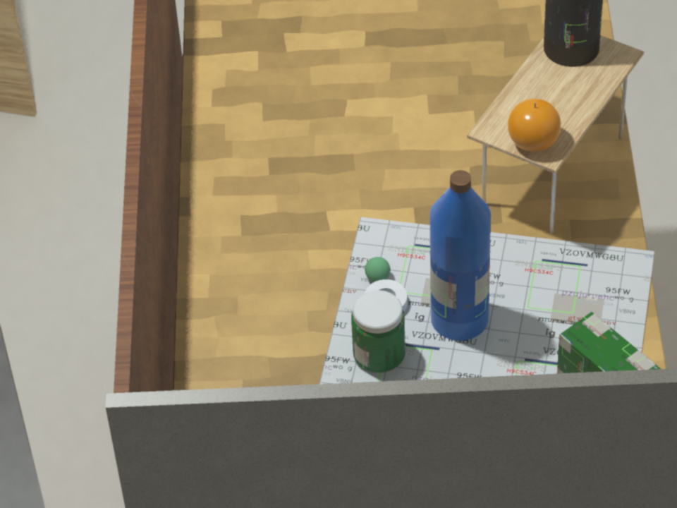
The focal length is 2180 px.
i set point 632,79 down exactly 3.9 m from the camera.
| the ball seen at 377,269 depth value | 2.6 m |
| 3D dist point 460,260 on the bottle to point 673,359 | 1.1 m |
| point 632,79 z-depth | 3.9 m |
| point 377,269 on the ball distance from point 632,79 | 1.4 m |
